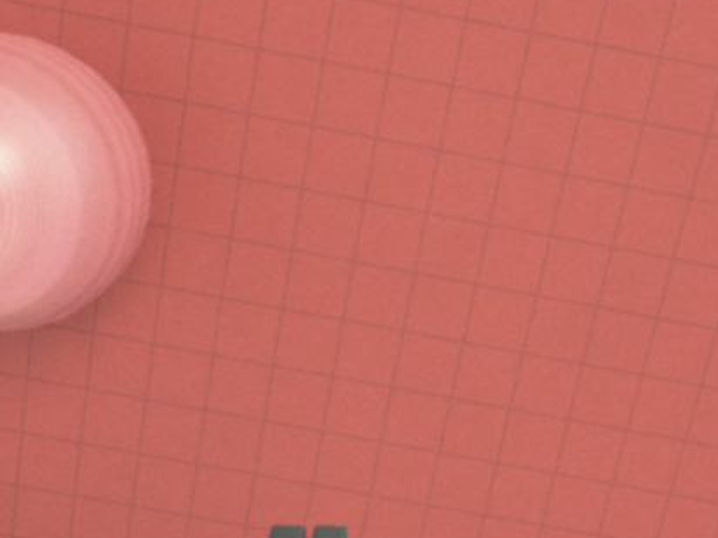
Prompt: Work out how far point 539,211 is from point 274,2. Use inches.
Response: The Euclidean distance from point 539,211 to point 274,2 measures 3.5 inches.

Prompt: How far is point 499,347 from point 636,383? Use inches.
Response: Going straight from point 499,347 to point 636,383 covers 1.6 inches.

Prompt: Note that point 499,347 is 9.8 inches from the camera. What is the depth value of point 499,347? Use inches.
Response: The depth at point 499,347 is 9.8 inches.

